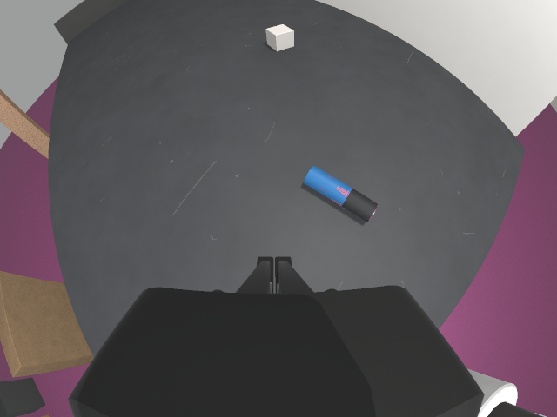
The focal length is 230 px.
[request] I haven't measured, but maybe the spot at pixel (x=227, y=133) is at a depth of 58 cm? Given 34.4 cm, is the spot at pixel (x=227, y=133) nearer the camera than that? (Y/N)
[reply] Y
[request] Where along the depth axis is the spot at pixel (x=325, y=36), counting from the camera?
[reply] approx. 29.4 cm
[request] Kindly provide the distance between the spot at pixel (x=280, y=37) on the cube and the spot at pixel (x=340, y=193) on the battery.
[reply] approx. 24.9 cm
